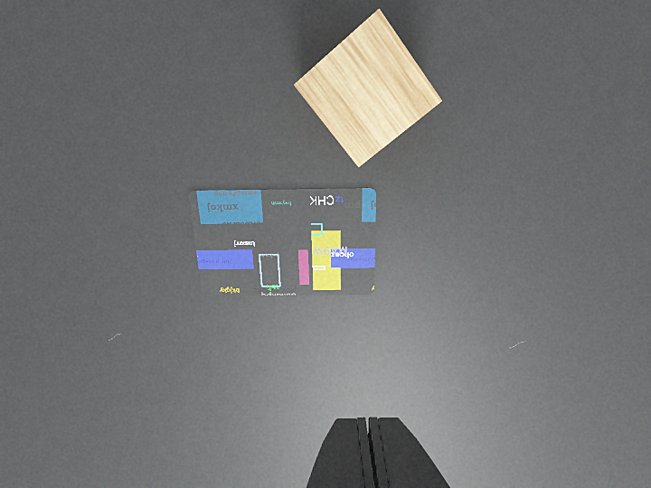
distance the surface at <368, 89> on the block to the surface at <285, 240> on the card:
8 centimeters
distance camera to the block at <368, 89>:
14 centimeters
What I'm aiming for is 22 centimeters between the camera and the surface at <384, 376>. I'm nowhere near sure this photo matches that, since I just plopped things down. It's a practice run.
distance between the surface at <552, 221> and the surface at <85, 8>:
22 centimeters
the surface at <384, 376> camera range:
23 centimeters
